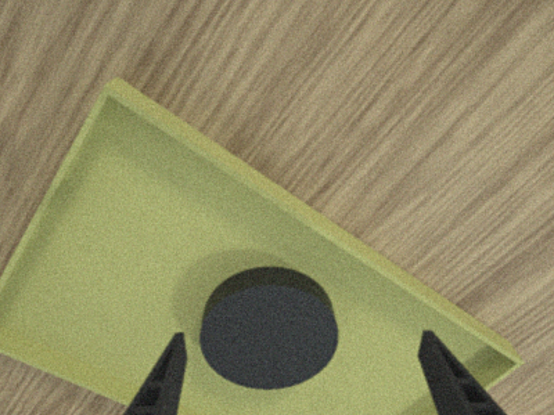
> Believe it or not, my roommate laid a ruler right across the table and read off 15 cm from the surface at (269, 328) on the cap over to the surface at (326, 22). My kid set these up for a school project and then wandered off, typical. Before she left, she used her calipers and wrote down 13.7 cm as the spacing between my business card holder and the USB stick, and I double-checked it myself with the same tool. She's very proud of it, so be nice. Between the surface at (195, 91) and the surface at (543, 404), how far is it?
31 cm.
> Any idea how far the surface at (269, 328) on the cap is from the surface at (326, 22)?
15 cm.
